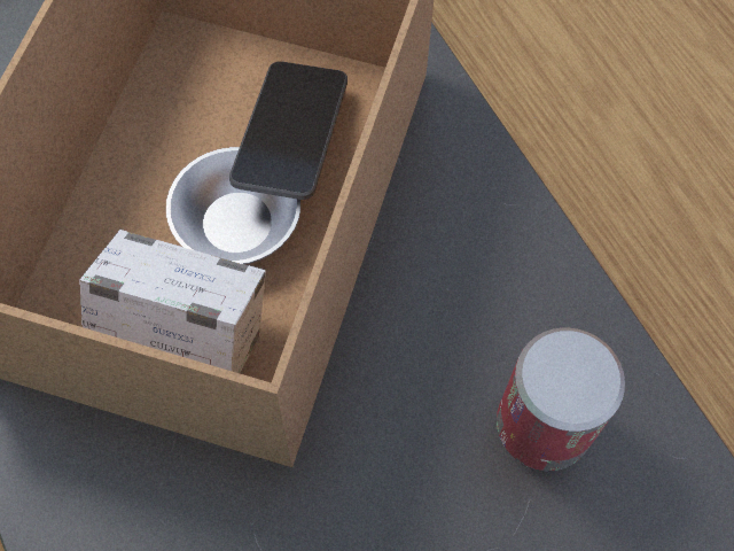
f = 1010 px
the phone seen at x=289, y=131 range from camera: 845 millimeters
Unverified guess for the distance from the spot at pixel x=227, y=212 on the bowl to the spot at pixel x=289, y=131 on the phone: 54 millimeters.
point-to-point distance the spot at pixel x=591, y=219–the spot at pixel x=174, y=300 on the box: 1034 millimeters
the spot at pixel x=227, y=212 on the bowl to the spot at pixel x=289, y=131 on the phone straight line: 86 millimeters
